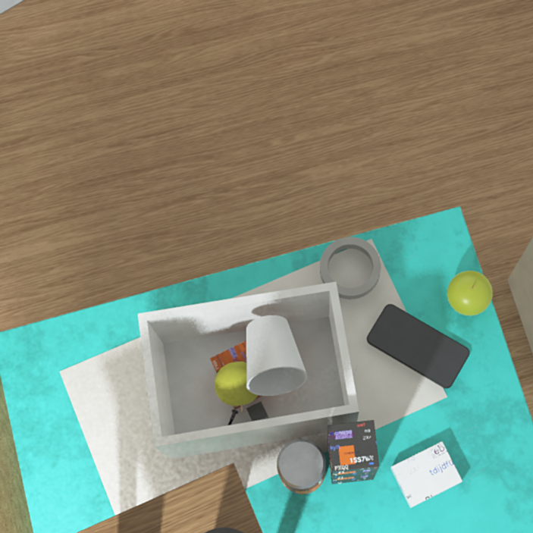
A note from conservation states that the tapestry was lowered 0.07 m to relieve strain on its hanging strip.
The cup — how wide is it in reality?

about 0.08 m

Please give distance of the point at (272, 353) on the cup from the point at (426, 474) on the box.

about 0.33 m

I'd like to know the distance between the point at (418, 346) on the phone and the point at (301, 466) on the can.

about 0.3 m

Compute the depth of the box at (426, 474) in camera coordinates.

about 1.71 m

